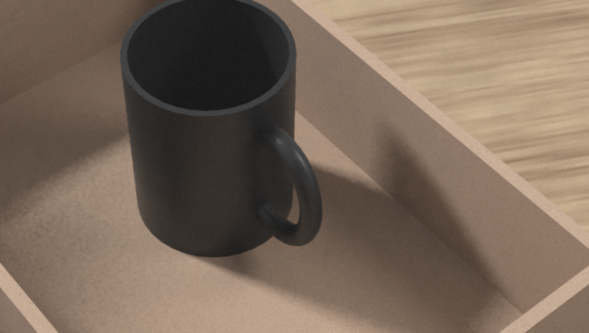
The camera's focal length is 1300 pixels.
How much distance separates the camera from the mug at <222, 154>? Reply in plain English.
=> In camera coordinates, the mug at <222, 154> has a depth of 0.551 metres.
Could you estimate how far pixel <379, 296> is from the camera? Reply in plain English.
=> The z-distance from the camera to pixel <379, 296> is 0.593 metres.
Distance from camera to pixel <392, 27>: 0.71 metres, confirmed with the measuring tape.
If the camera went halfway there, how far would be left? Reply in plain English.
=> That comes to 0.355 metres.
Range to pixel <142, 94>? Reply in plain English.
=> The camera depth at pixel <142, 94> is 0.536 metres.
